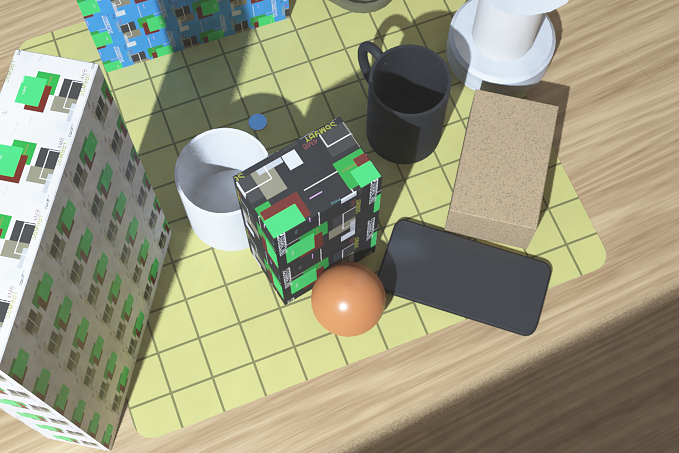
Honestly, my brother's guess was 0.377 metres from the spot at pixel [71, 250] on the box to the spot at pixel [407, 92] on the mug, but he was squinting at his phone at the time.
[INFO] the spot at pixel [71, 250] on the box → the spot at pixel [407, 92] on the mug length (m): 0.427
